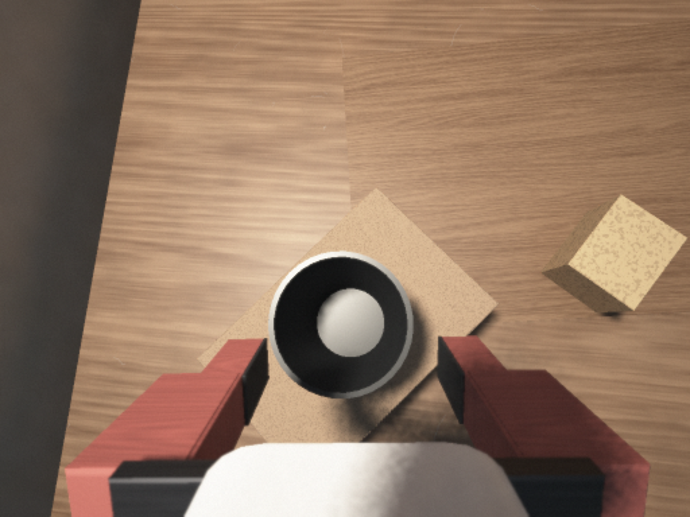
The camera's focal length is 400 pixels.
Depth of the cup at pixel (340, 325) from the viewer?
28.8 cm
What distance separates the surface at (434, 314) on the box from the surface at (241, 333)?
14.3 cm
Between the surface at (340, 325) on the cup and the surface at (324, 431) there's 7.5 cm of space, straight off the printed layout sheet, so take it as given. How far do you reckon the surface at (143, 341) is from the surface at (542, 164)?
39.8 cm
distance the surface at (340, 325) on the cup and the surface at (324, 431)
7.5 cm
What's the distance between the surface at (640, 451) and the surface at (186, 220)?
43.7 cm
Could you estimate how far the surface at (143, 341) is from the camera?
36.7 cm
